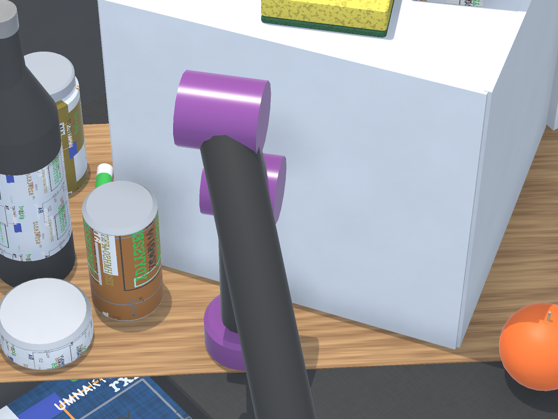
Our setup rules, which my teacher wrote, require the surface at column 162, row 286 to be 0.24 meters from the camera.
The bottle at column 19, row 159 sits 1.46 meters from the camera.
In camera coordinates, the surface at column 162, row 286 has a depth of 1.56 meters.
